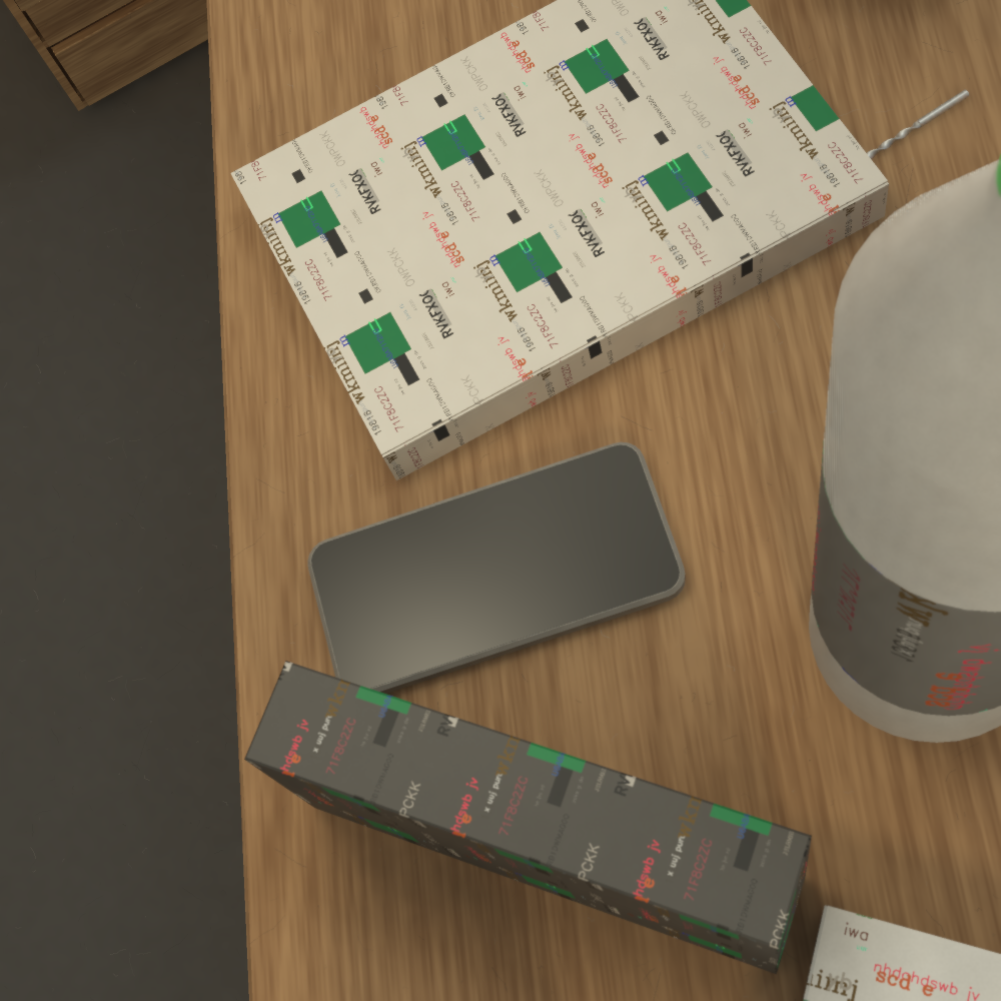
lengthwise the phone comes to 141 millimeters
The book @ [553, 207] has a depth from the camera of 633 millimeters.
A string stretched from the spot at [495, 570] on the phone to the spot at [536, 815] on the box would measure 139 millimeters.
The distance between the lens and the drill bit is 645 millimeters.
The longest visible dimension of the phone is 141 millimeters.
